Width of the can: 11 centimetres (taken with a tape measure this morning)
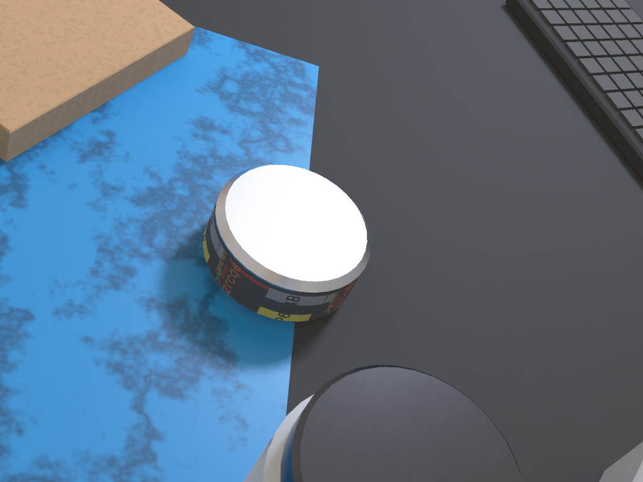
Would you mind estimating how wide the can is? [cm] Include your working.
Actual size ≈ 11.0 cm (as stated)
There's nothing to calculate: the width is 11.0 cm.
